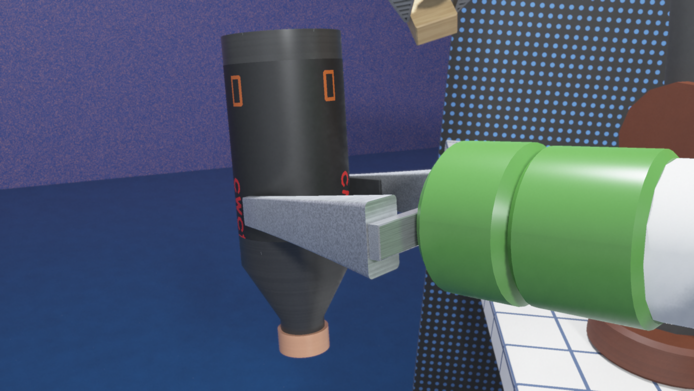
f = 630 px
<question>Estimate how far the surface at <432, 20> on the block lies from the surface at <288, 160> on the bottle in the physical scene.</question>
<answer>About 447 mm.</answer>
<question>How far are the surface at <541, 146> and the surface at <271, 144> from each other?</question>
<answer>About 134 mm.</answer>
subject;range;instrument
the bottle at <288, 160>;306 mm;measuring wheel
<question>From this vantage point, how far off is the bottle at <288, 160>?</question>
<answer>306 mm.</answer>
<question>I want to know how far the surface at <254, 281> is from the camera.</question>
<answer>About 334 mm.</answer>
